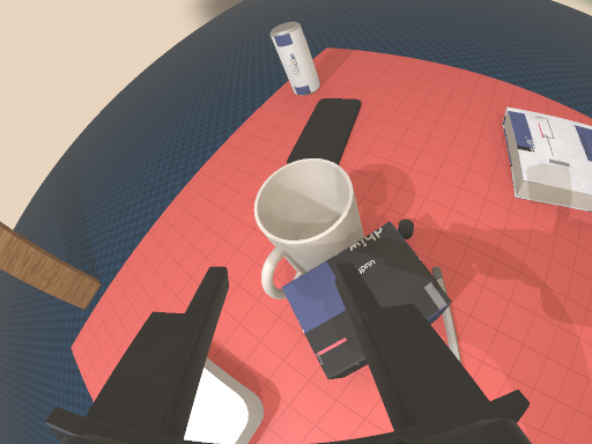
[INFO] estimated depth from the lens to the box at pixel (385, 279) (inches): 7.8
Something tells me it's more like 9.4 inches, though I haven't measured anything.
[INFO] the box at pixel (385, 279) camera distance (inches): 7.8
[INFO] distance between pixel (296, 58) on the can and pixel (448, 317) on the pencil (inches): 16.9
